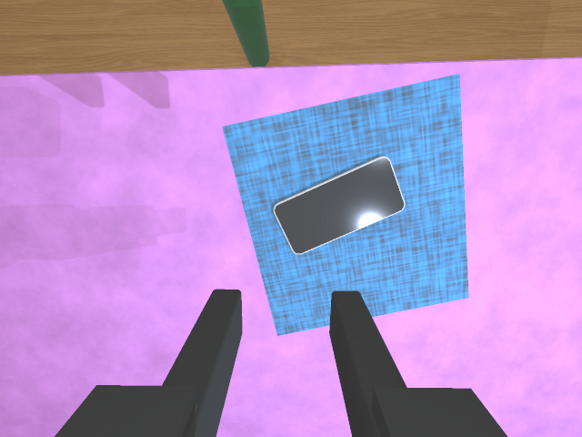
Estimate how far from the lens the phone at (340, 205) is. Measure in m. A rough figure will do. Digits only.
0.35
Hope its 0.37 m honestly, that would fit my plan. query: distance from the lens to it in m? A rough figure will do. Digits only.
0.35
